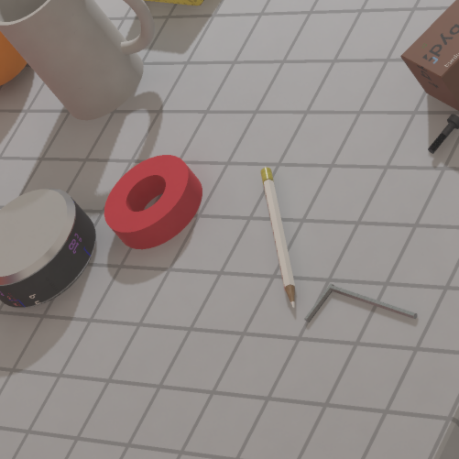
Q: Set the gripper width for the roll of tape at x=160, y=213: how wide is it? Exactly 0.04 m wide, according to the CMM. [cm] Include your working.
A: Physical size ≈ 4.0 cm, as given
Answer: 4.0 cm
